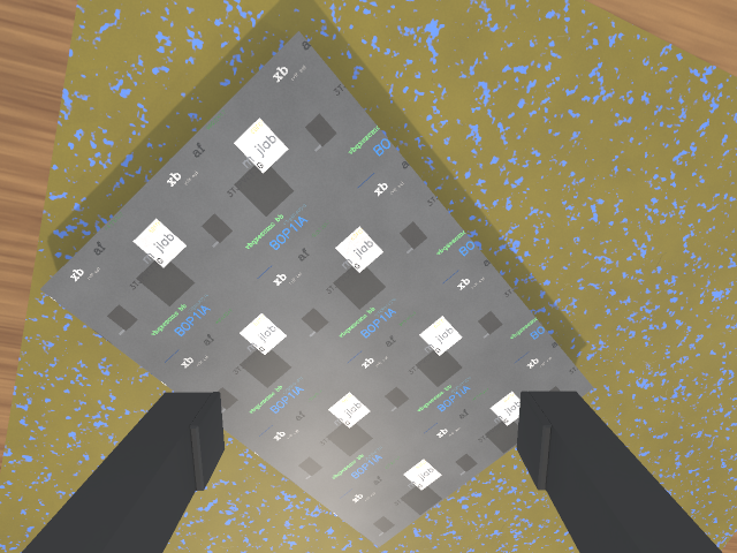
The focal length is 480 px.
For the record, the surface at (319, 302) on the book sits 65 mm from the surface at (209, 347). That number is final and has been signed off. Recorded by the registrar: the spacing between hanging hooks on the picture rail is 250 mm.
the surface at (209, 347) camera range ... 259 mm
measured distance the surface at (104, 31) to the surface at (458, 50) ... 168 mm
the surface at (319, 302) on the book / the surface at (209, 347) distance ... 65 mm
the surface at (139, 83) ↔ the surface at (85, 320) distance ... 122 mm
